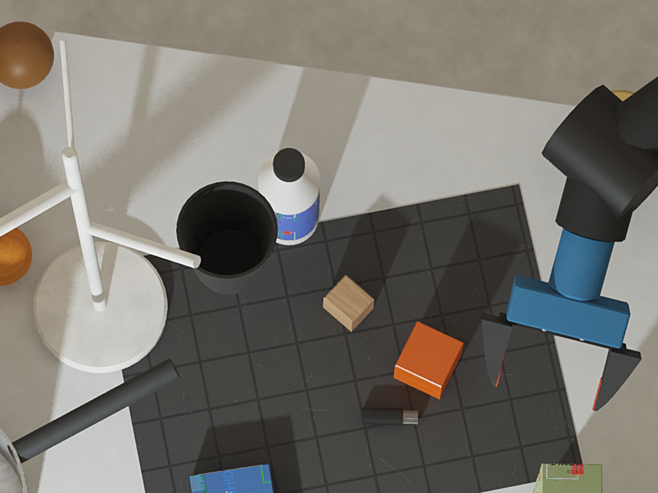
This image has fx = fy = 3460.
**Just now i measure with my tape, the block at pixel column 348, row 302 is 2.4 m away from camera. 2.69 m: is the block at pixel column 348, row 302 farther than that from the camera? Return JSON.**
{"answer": false}

